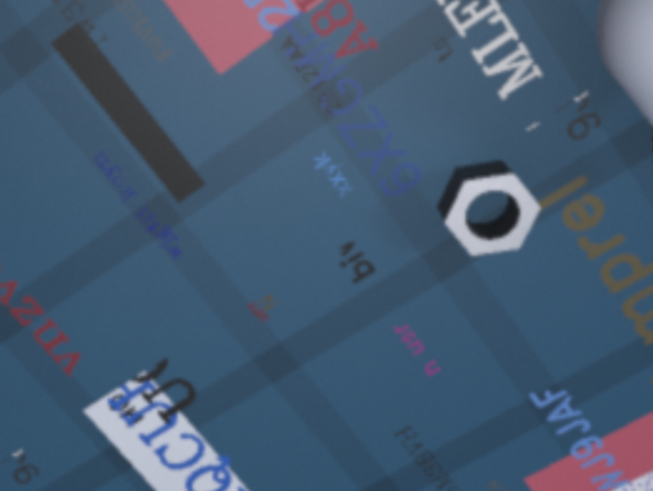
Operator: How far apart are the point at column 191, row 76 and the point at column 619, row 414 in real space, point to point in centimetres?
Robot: 14.6 centimeters.
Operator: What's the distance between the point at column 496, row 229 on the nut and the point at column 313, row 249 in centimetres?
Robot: 4.4 centimeters.
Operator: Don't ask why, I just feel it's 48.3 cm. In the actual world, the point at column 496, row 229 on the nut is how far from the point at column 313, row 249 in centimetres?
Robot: 4.4 centimeters.
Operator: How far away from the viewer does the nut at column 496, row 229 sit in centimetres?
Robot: 23 centimeters.
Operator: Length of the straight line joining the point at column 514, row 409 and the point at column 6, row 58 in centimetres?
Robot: 16.2 centimeters.
